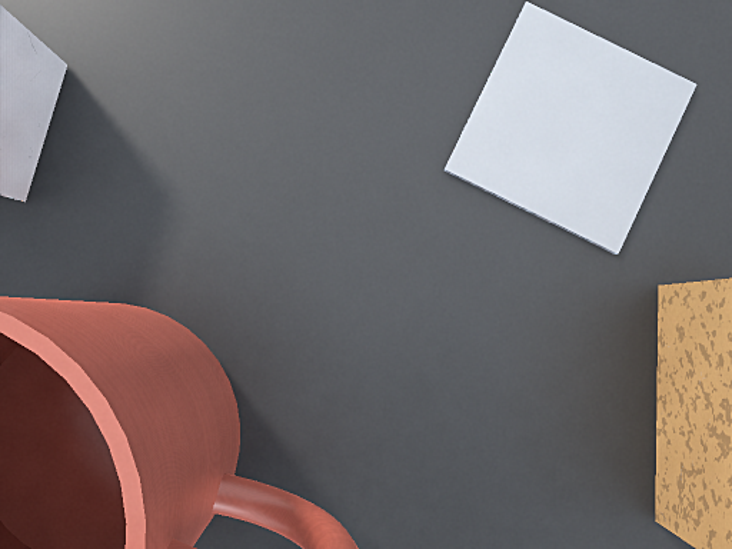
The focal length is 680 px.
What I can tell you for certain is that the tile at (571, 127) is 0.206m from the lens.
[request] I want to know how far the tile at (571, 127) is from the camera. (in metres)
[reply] It's 0.206 meters.
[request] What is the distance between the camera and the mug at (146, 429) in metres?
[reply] 0.118 meters from the camera.
